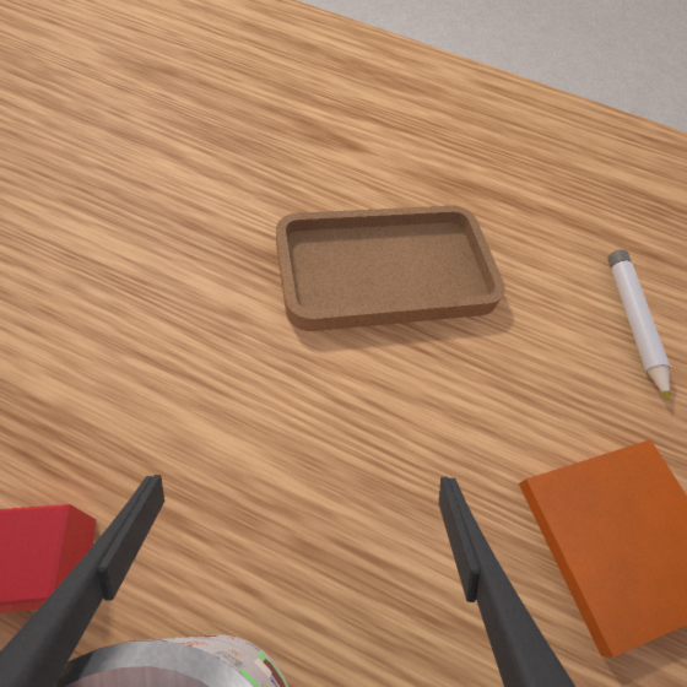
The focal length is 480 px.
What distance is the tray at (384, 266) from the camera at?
30.1 cm
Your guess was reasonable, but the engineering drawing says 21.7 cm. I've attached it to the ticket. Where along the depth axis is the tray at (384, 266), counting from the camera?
21.7 cm
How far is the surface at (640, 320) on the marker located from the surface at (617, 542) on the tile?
9.9 cm
